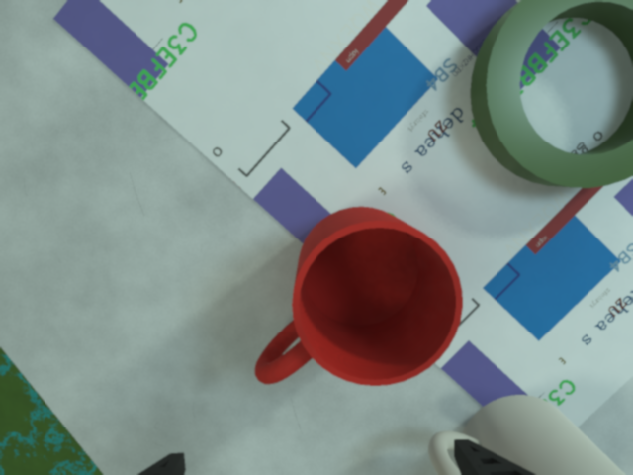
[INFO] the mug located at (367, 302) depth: 27 centimetres.
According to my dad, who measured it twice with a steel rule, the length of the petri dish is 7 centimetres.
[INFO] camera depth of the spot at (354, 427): 28 centimetres.
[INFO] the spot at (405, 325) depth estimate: 25 centimetres.
